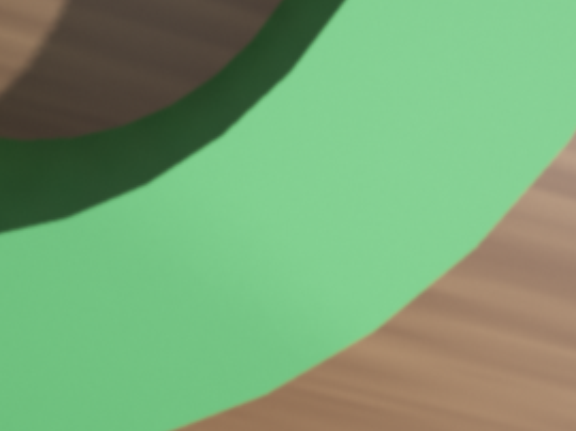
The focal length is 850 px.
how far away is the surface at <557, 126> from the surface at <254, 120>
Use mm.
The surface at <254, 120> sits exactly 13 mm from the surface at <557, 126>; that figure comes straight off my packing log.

13 millimetres

